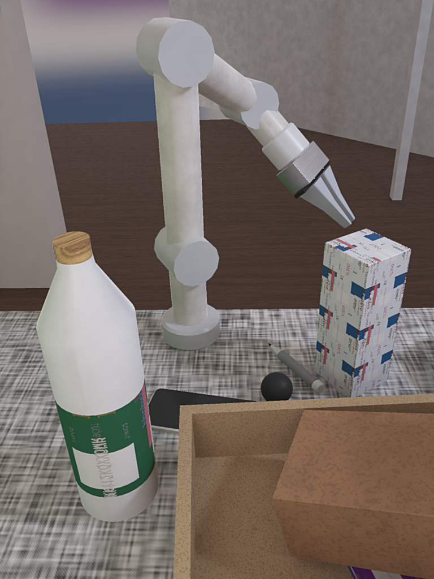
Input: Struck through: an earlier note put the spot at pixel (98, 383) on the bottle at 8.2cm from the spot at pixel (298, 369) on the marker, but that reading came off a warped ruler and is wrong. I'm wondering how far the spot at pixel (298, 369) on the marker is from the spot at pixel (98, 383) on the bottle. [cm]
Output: 35.6cm
